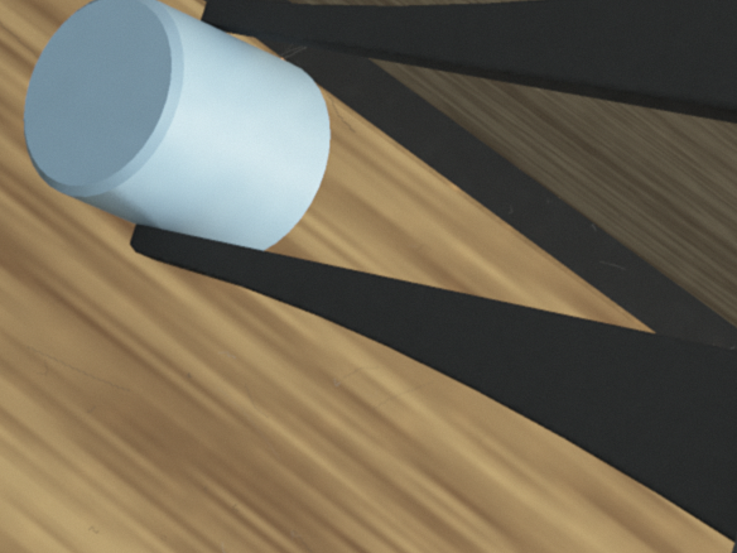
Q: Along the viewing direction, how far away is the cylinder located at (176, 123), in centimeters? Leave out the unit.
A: 67.2
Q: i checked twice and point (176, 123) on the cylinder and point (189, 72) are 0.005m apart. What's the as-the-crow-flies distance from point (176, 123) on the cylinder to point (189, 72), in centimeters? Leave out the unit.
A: 0.5
